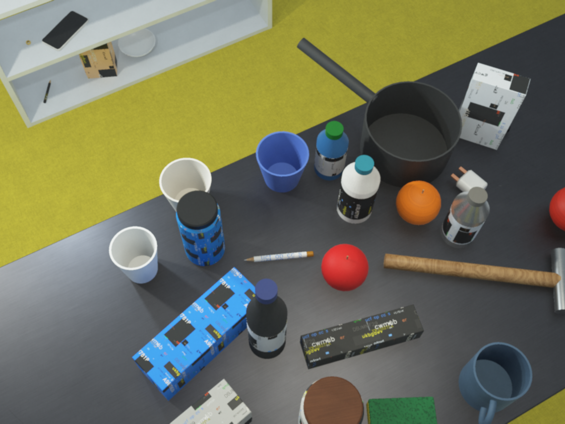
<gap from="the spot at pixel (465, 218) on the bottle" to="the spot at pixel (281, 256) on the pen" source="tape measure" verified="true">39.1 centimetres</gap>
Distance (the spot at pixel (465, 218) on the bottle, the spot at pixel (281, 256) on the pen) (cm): 39.1
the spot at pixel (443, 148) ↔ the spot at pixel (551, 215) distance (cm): 28.3
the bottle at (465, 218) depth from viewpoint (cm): 139.3
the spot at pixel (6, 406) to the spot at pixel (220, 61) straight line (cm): 196.3
